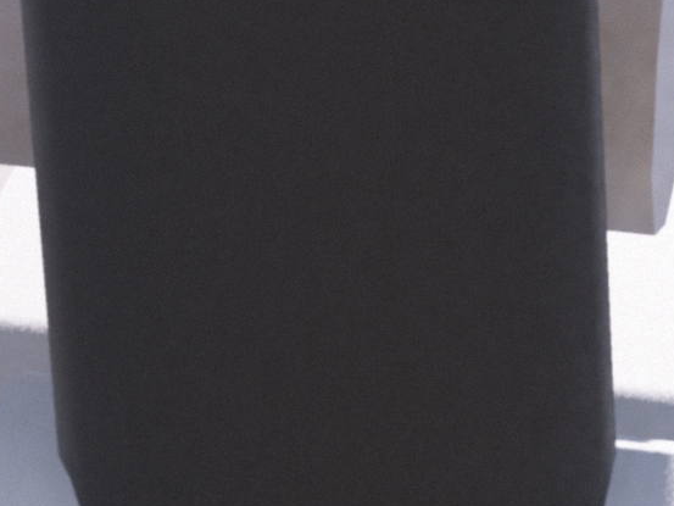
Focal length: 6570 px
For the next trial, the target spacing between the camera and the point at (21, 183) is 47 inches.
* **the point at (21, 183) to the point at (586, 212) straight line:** 9 inches
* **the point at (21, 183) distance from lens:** 43 inches
